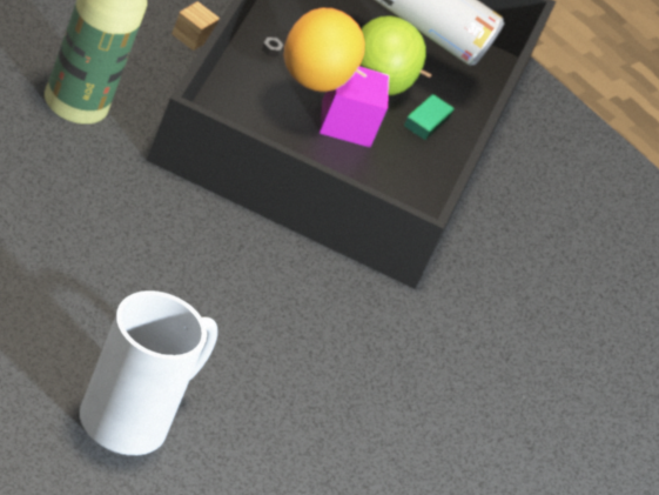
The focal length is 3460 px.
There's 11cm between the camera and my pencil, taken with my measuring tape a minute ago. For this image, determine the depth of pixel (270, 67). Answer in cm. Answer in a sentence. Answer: The camera sees pixel (270, 67) at a depth of 316 cm.
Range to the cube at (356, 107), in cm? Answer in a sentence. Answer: Relative to the camera, the cube at (356, 107) sits at a depth of 309 cm.
